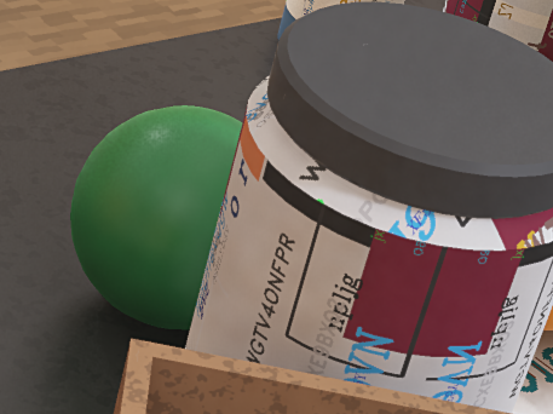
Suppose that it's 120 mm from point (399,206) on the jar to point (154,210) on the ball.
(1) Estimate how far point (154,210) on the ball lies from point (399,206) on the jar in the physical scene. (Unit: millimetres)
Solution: 120 mm
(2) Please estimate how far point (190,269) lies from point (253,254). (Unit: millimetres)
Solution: 83 mm
